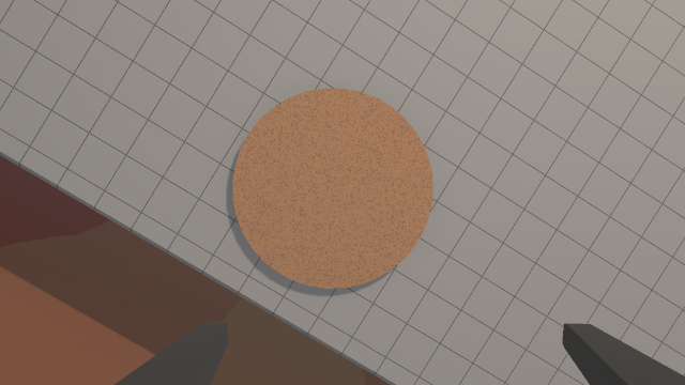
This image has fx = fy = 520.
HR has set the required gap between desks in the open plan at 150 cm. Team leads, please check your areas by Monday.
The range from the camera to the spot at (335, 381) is 39.3 cm.
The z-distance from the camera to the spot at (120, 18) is 22 cm.
